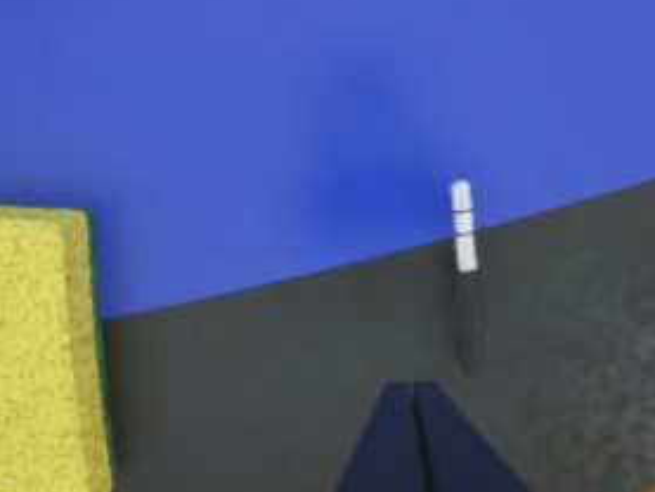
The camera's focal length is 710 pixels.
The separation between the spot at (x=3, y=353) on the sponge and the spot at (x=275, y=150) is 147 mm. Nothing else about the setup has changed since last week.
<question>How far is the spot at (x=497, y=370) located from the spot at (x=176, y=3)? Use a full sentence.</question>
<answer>Going straight from the spot at (x=497, y=370) to the spot at (x=176, y=3) covers 216 mm.</answer>
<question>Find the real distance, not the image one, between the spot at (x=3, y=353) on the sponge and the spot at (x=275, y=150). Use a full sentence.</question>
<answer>Going straight from the spot at (x=3, y=353) on the sponge to the spot at (x=275, y=150) covers 147 mm.</answer>
